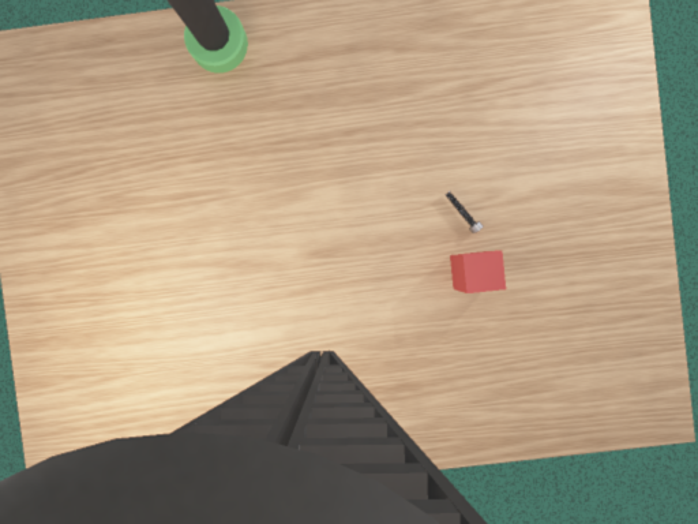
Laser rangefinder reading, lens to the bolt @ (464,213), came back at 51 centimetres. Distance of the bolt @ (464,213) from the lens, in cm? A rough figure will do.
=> 51
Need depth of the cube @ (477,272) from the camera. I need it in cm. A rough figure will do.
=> 46
